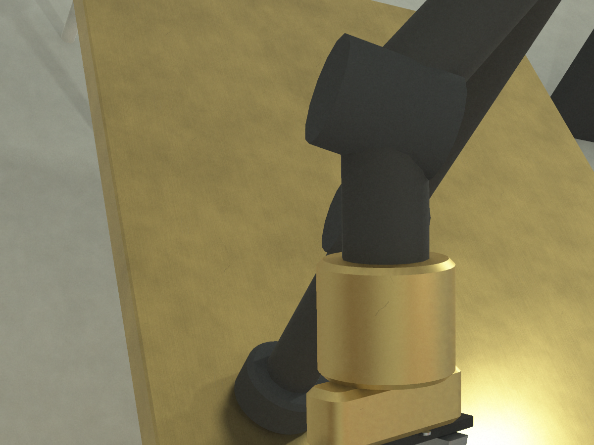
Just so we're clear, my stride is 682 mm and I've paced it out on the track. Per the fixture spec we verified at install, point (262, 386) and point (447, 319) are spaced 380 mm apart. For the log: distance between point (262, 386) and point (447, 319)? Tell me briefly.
Measured point to point, point (262, 386) and point (447, 319) are 380 mm apart.
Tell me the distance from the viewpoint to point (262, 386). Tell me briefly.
Point (262, 386) sits 935 mm from the camera.
